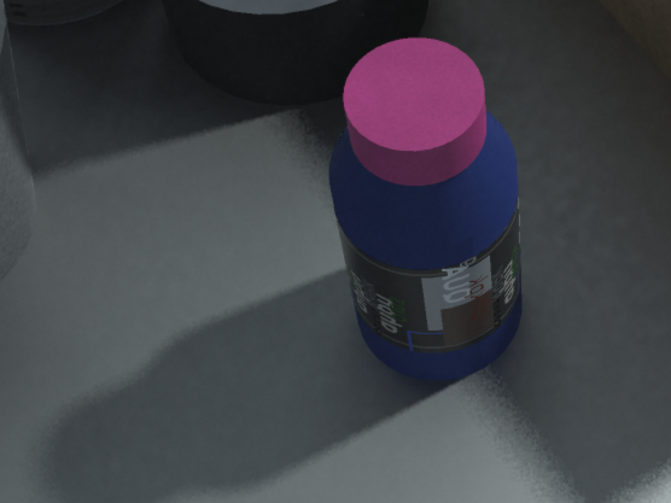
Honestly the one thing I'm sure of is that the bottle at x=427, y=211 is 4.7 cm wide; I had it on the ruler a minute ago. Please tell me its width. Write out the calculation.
Physical span ≈ 4.7 cm (as stated)
No estimate is needed, so the answer is 4.7 cm.
